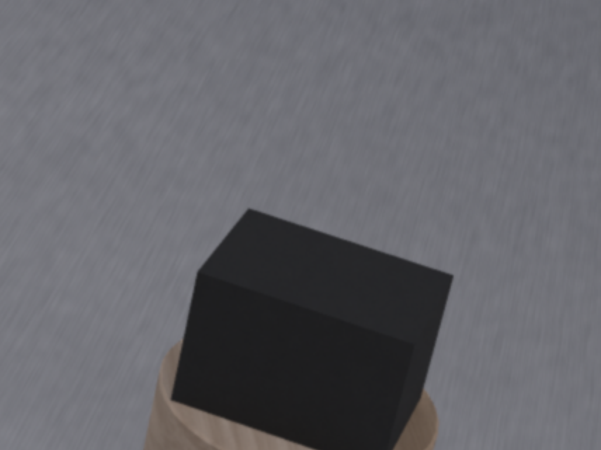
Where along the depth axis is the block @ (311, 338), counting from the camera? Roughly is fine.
About 38 cm.
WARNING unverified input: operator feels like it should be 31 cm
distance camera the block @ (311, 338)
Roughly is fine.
Close to 38 cm.
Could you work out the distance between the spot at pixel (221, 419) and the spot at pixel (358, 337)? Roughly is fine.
About 3 cm, straight-line.
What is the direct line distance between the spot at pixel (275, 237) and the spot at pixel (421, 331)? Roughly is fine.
Roughly 4 cm in a straight line.
